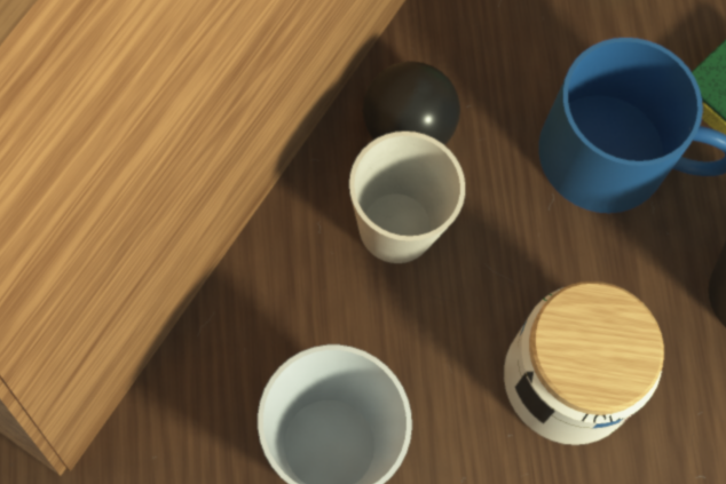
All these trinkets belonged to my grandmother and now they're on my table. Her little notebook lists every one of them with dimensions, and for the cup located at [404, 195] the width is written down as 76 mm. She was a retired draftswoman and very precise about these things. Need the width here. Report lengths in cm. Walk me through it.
True span = 7.6 cm (given)
No estimate is needed, so the answer is 7.6 cm.
